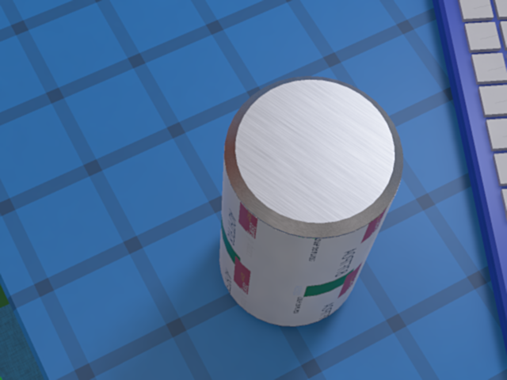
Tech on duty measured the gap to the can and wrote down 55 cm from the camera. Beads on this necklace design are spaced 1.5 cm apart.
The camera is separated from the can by 55 cm.
